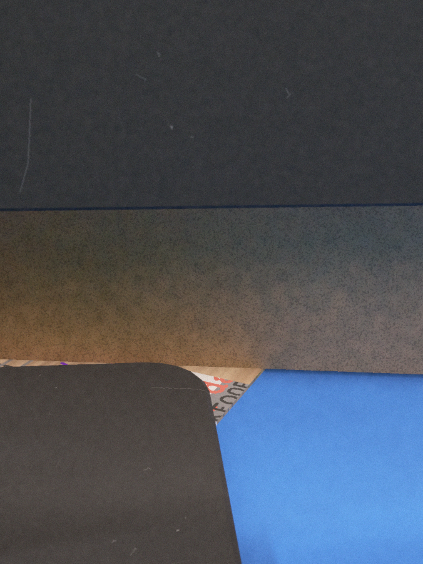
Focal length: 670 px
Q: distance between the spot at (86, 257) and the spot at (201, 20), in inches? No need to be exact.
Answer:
It's about 6 inches.
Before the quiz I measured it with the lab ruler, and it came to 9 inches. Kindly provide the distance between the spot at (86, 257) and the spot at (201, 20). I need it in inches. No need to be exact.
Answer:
No need to estimate: it's 9 inches.
